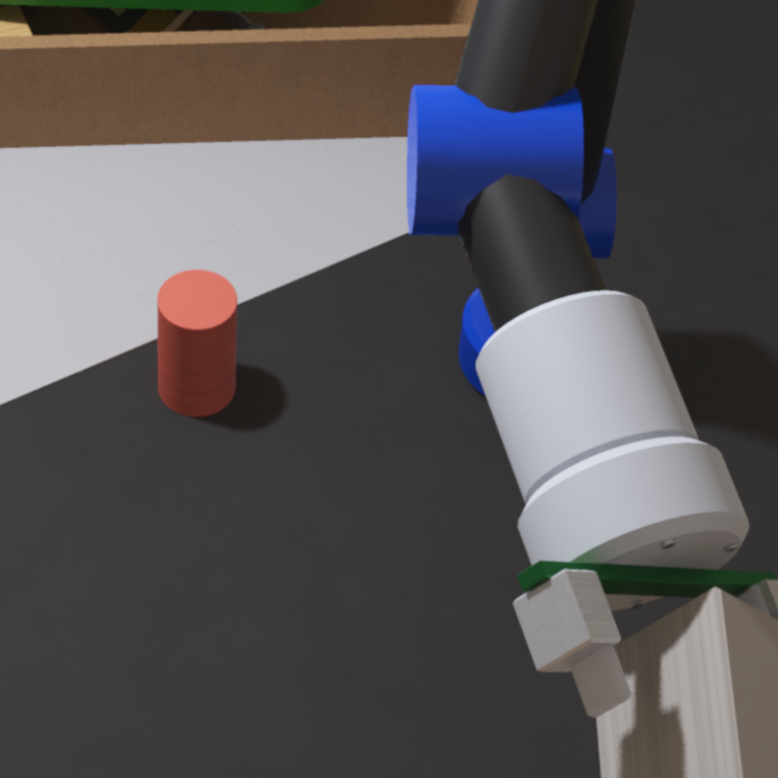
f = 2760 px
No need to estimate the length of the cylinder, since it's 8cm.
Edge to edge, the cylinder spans 4cm.
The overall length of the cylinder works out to 8cm.
